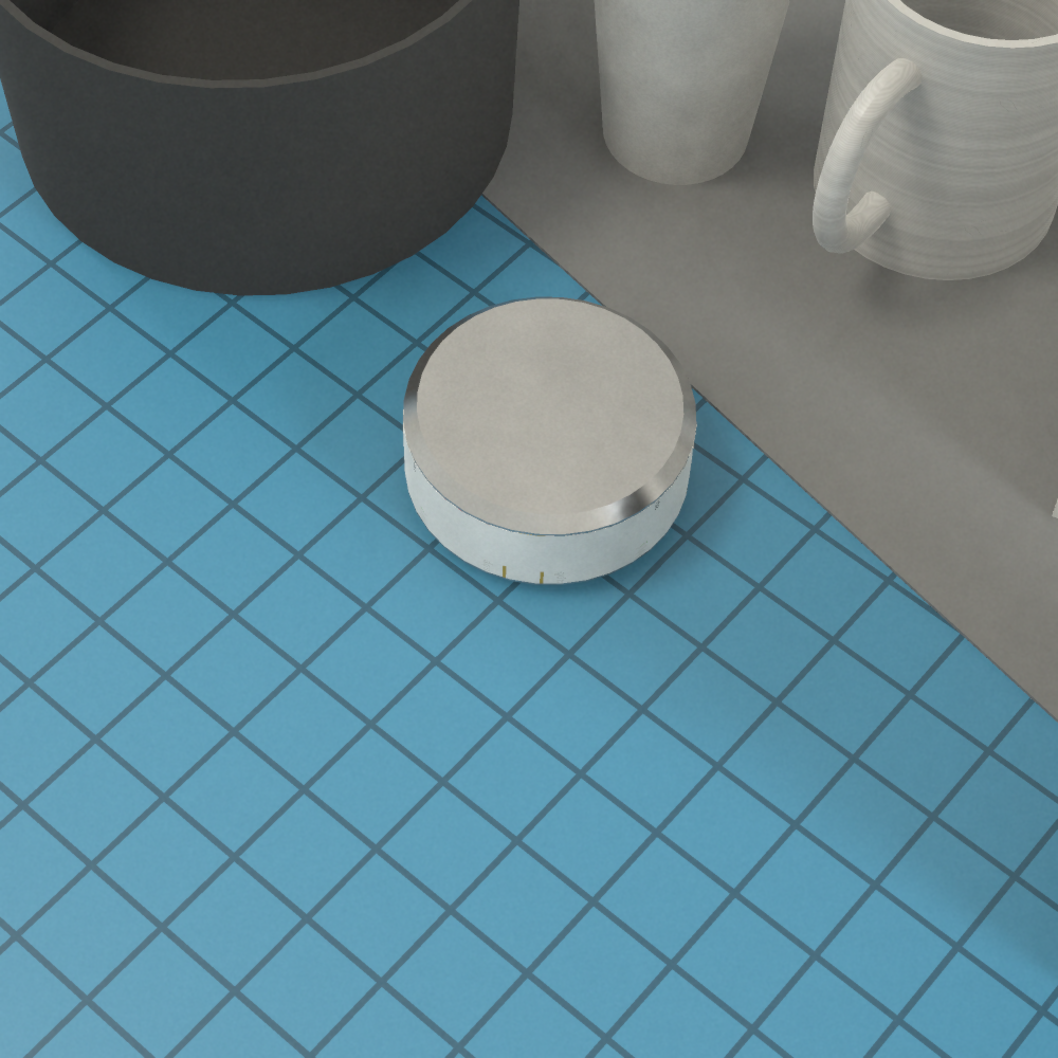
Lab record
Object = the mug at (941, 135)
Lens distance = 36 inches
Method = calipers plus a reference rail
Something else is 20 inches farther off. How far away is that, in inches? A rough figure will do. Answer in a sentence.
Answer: That would be 56 inches.
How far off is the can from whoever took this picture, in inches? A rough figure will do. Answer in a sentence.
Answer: The camera is 35 inches from the can.
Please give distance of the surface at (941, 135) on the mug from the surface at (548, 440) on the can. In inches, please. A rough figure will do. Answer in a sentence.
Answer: I get 8 inches.
